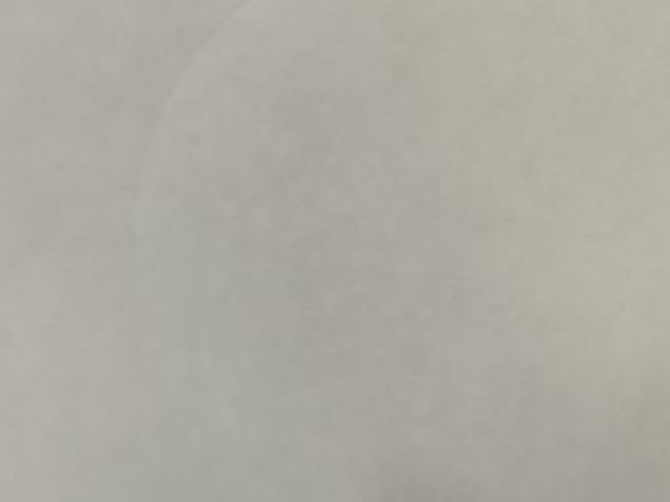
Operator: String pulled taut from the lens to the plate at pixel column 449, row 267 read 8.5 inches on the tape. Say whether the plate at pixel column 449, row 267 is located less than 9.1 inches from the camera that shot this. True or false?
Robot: True.
